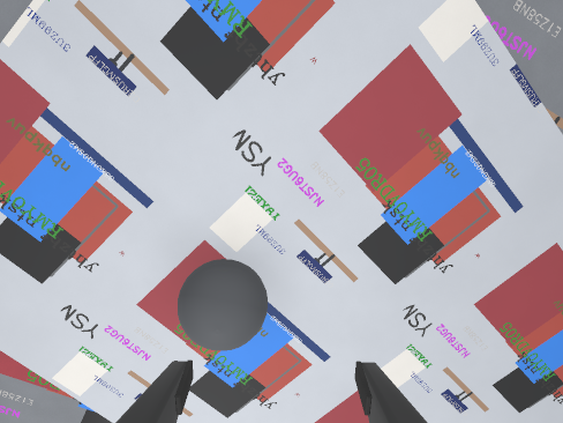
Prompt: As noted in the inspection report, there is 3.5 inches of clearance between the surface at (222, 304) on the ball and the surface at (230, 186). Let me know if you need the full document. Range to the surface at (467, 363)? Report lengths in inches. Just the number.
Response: 13.1

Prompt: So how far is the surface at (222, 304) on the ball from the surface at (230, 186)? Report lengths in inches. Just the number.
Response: 3.5

